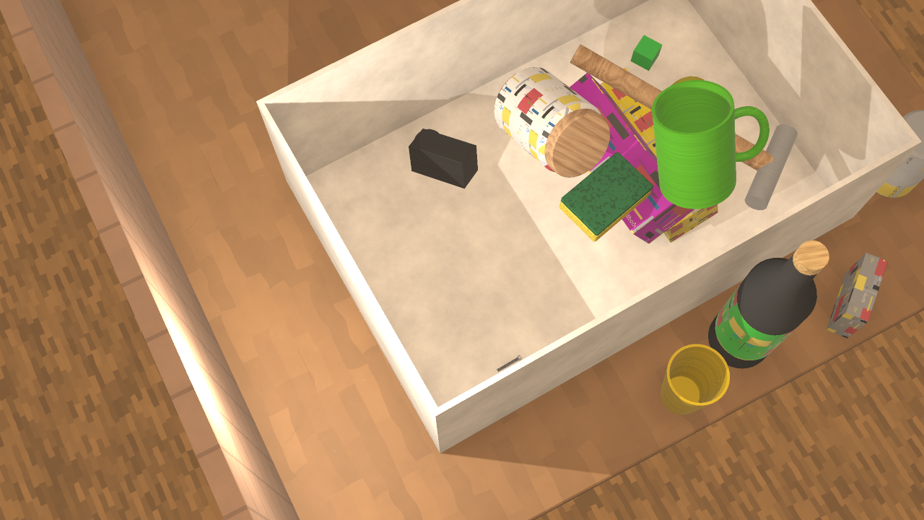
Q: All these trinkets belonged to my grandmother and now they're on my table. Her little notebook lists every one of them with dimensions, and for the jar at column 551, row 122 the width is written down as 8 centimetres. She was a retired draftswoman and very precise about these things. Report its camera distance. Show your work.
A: Real size: about 8.0 cm (from the question)
Edges: (528, 153), (575, 92)
Apparent size = sqrt((575 - 528)^2 + (153 - 92)^2) = 77 px
Focal length: about 1100 px
Depth = focal length * real size / apparent size = 1100 * 8.0 / 77 = 114.3 cm
